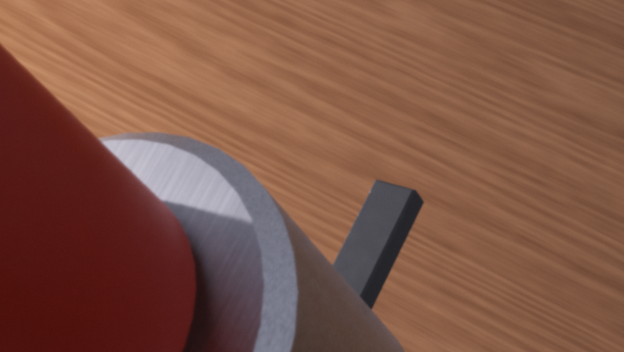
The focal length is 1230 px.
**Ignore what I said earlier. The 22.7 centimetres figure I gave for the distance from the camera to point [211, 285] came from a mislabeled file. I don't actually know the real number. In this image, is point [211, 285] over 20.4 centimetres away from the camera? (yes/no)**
No

